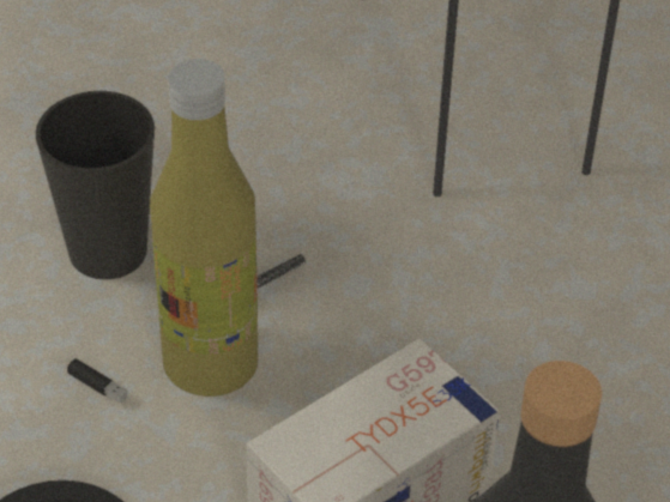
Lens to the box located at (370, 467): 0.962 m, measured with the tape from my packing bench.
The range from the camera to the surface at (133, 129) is 1.13 m.
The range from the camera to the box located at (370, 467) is 0.962 m.
